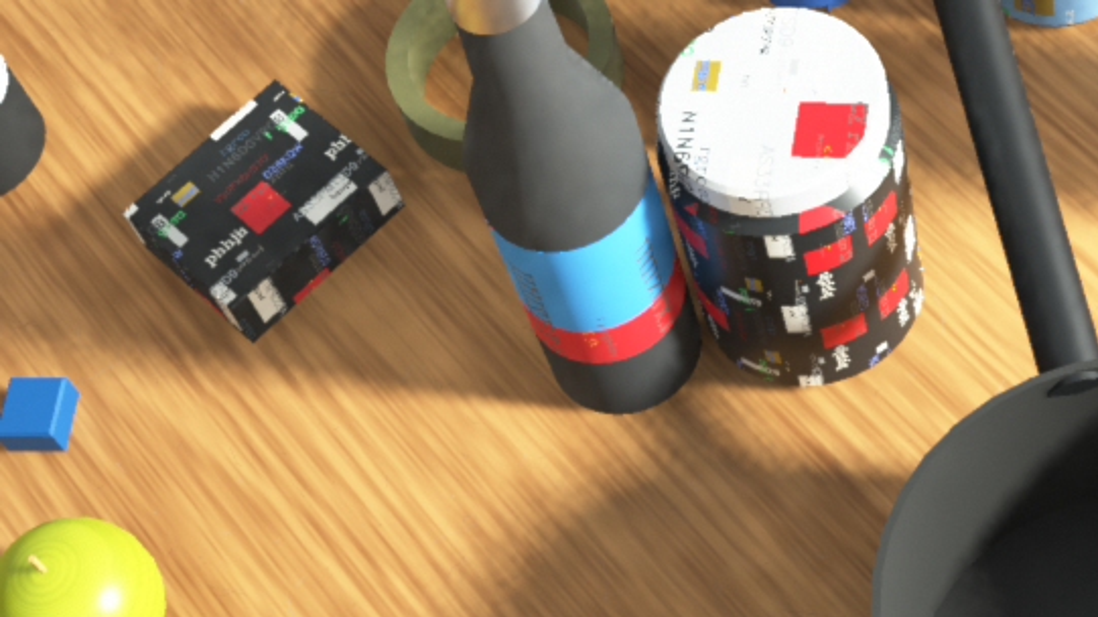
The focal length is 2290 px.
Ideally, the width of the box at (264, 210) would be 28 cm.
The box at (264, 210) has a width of 9 cm.
